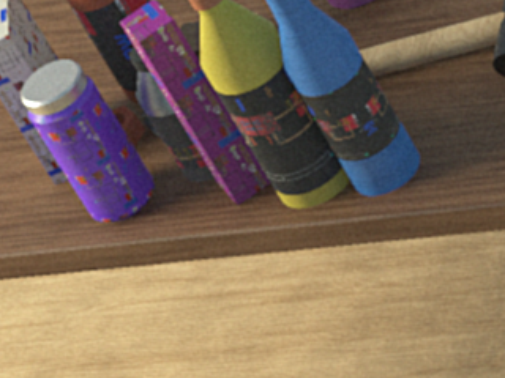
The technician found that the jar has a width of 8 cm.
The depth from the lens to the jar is 547 cm.
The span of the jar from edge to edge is 8 cm.
